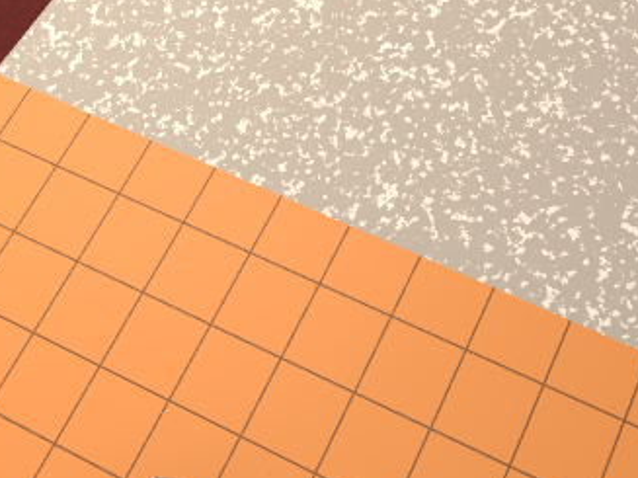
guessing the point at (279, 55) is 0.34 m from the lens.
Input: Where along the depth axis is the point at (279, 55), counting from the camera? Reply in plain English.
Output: The camera sees the point at (279, 55) at a depth of 0.41 m.
